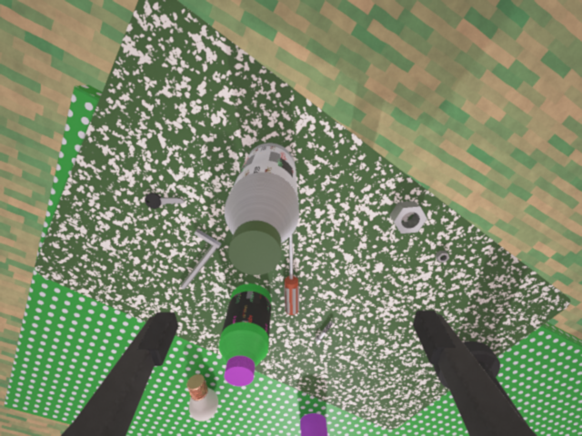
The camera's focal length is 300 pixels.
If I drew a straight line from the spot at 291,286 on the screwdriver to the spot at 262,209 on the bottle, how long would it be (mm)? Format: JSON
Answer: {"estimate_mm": 207}
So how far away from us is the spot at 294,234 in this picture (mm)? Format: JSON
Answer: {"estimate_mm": 361}
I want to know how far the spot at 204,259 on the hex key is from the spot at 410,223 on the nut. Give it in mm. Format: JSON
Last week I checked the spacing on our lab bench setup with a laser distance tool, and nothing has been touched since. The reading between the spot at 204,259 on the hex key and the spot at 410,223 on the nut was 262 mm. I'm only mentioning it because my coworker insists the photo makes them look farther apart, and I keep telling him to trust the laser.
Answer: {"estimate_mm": 262}
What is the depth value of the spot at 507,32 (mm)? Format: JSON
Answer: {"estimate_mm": 1039}
